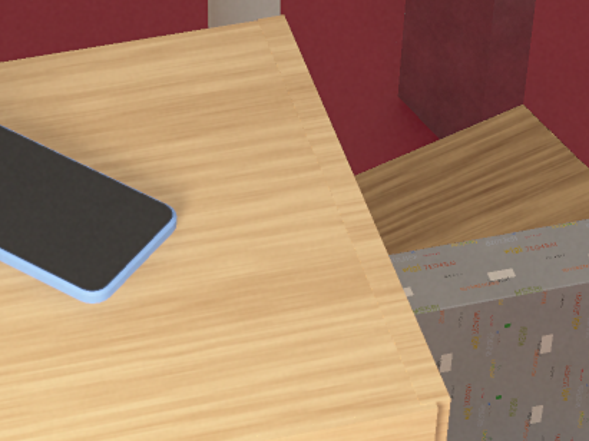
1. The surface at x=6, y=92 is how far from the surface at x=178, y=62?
approximately 0.09 m
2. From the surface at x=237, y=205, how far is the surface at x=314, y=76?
approximately 2.17 m
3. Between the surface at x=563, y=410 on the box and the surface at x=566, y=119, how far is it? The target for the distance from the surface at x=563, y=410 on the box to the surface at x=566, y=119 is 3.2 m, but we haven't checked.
approximately 1.84 m
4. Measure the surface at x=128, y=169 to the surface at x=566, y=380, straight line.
approximately 0.39 m
